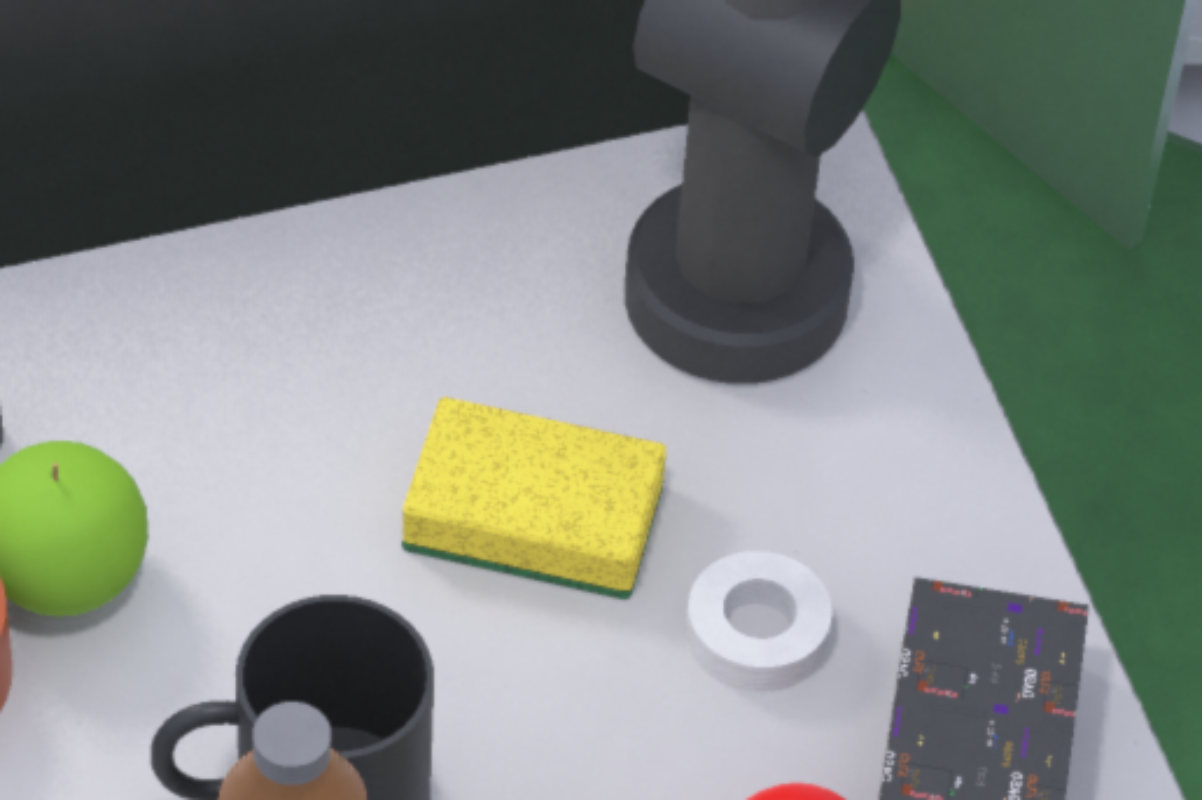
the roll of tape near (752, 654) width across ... 0.06 metres.
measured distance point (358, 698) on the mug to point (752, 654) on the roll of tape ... 0.17 metres.
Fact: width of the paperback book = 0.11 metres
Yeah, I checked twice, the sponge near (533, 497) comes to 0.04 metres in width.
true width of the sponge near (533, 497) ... 0.04 metres.
